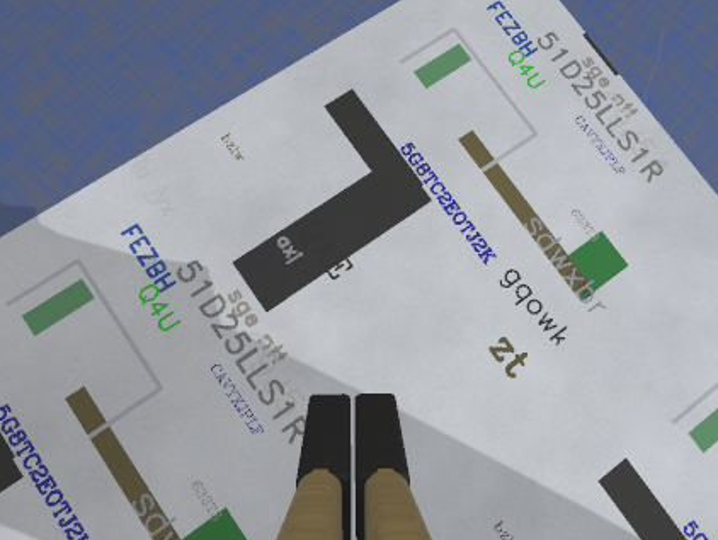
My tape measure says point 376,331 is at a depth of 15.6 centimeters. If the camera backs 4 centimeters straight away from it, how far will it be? 19.6 centimeters
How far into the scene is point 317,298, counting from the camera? Approx. 15.6 centimeters
